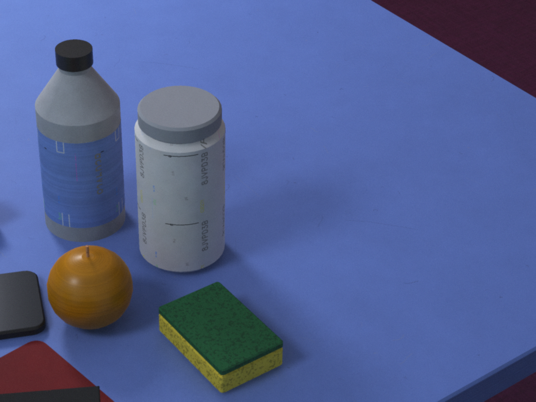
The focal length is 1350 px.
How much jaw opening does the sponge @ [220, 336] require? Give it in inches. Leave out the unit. 2.4
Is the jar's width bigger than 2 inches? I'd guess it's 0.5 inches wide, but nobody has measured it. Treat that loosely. Yes.
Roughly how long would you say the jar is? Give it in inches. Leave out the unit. 6.1
